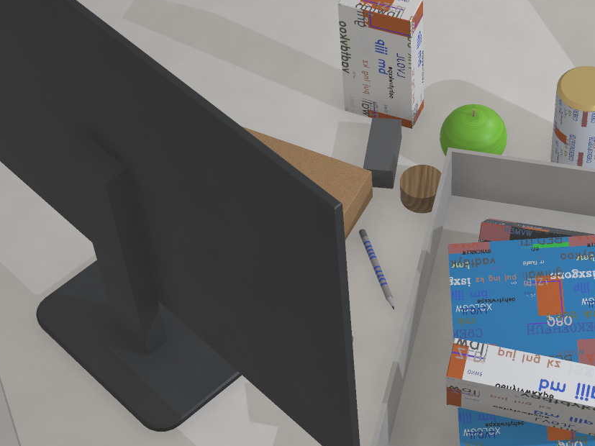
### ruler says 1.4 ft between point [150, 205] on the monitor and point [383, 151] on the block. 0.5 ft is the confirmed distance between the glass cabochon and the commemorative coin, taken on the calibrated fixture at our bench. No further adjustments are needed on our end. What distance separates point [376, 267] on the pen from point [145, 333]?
I get 0.9 ft.

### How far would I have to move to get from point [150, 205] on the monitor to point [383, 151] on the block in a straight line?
I'll go with the given 1.4 ft.

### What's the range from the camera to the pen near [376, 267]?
The camera is 5.9 ft from the pen near [376, 267].

